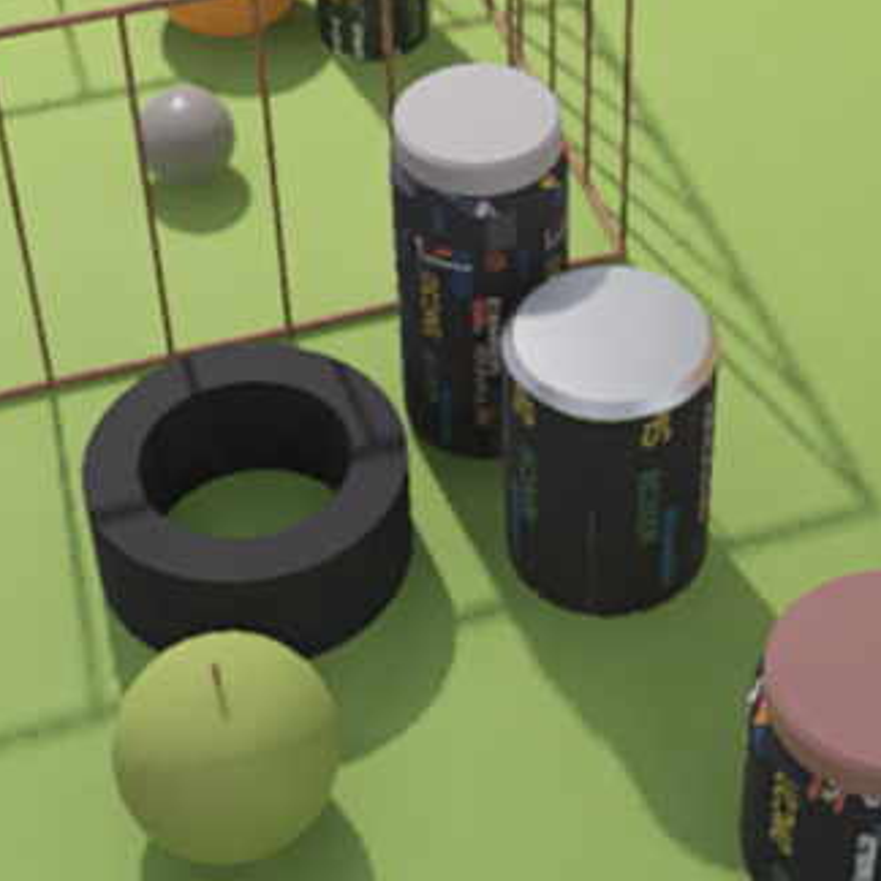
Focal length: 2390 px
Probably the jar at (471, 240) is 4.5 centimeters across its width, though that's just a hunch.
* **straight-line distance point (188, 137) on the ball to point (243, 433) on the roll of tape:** 16.3 centimeters
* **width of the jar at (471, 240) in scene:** 6.1 centimeters
